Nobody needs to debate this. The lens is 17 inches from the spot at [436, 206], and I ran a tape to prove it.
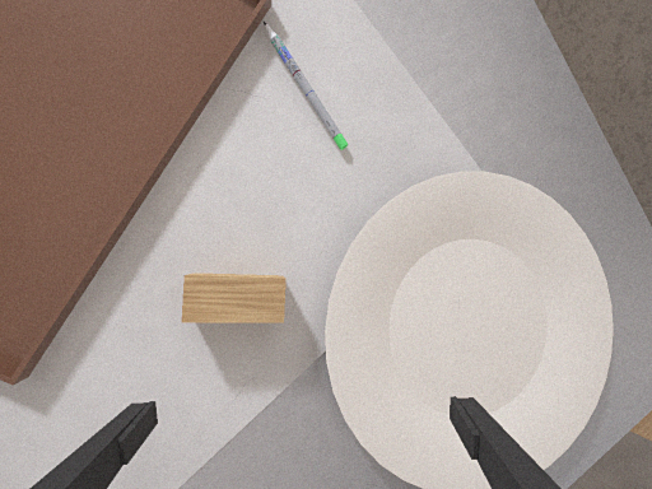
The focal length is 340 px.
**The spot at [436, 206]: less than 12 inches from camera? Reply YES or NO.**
NO.

